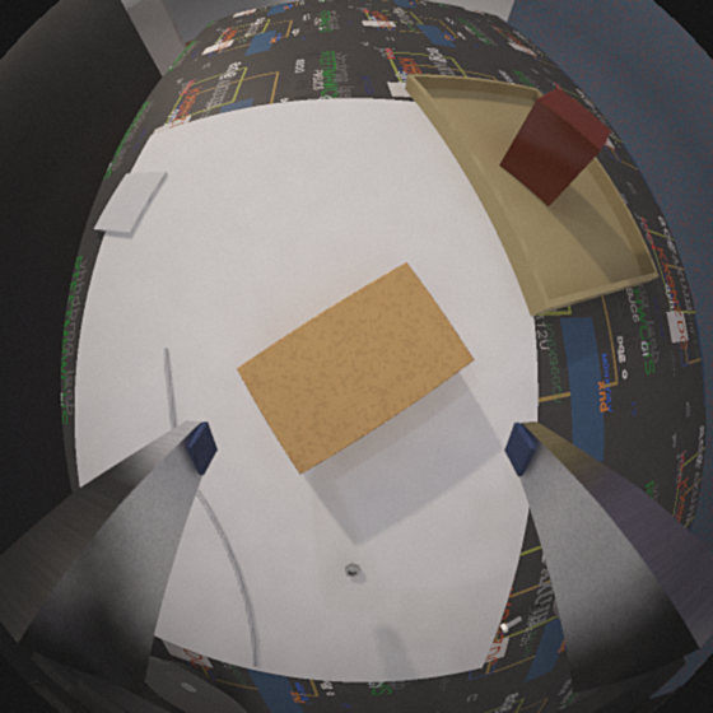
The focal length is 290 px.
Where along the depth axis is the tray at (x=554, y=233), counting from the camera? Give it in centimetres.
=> Depth: 19.2 centimeters.
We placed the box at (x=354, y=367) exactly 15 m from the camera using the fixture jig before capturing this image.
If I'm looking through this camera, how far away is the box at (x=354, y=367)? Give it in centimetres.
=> Roughly 14.7 centimeters. The 15 m figure must have the wrong number or unit.
